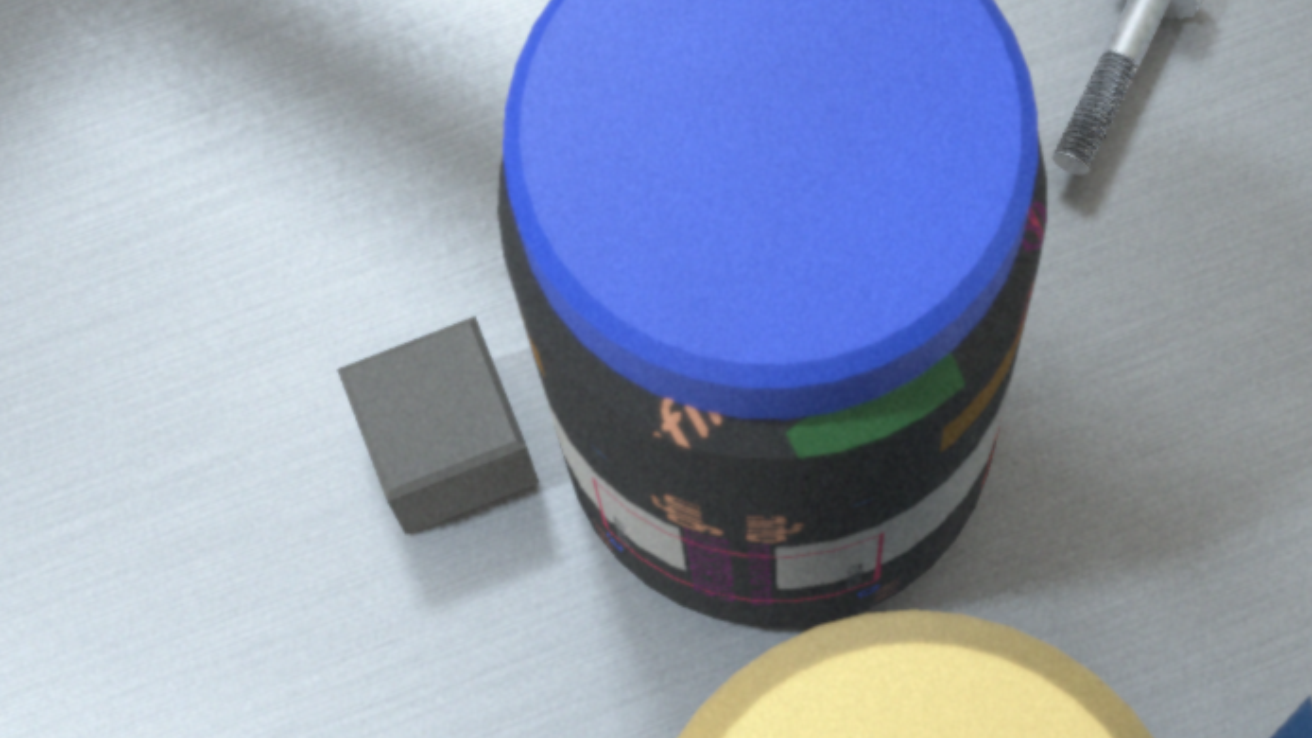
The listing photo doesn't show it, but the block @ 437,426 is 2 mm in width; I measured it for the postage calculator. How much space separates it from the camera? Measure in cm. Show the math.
2 mm can't be right, so I'll go by the picture.
Actual size ≈ 2.0 cm
Opposite edges: (370, 452), (507, 399)
Size in the image = √((507 - 370)² + (452 - 399)²) = 147 px
Focal length ≈ 2740 px
Depth = focal length × actual size / size in the image = 2740 × 2.0 / 147 = 37.3 cm
